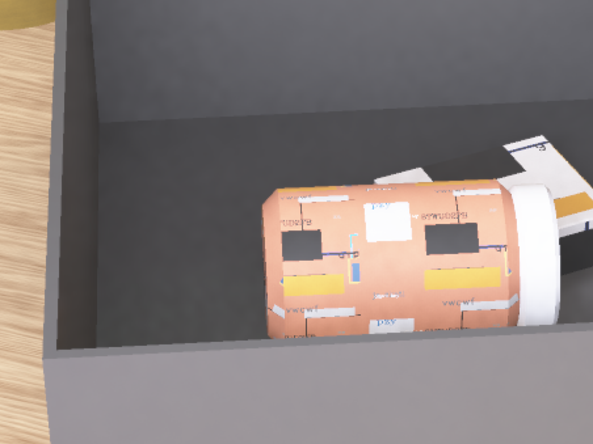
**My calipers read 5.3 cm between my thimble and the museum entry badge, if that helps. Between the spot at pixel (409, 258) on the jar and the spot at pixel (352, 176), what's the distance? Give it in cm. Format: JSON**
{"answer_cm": 21.7}

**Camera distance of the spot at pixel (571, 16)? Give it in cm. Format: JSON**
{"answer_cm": 122.4}

